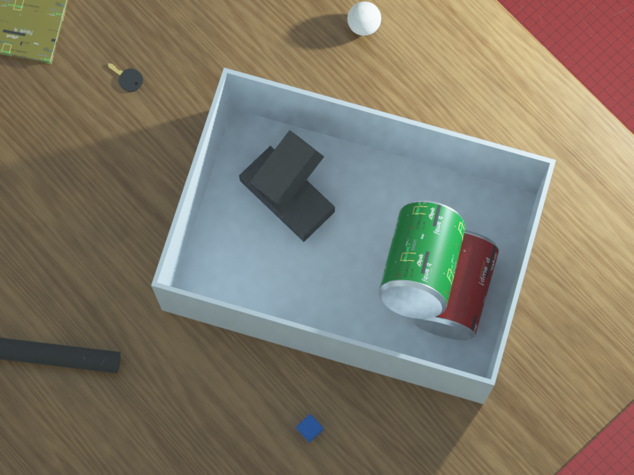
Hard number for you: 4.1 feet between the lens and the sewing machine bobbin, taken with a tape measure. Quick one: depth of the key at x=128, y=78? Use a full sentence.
The scene depth at the key at x=128, y=78 is 6.3 feet.

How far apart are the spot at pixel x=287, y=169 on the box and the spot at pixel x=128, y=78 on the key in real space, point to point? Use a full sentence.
The Euclidean distance from the spot at pixel x=287, y=169 on the box to the spot at pixel x=128, y=78 on the key measures 0.8 feet.

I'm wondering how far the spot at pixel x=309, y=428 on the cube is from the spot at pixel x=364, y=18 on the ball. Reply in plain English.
Straight-line distance, the spot at pixel x=364, y=18 on the ball to the spot at pixel x=309, y=428 on the cube: 1.6 feet.

